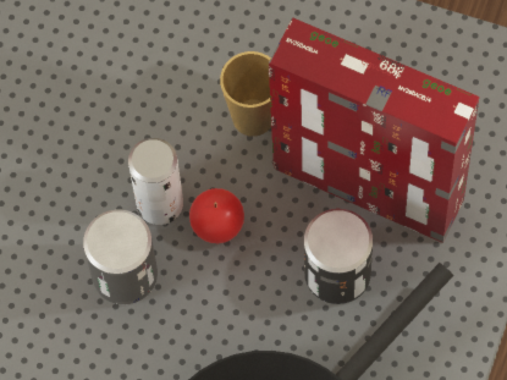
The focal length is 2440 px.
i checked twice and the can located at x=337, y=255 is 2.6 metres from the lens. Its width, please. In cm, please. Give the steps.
Depth ≈ 260.0 cm (as stated)
Edge pixels: (304, 256), (370, 256)
Size in pixels = 370 − 304 = 66 px
Real size = depth × size in pixels ÷ focal length = 260.0 × 66 ÷ 2440 = 7.0 cm
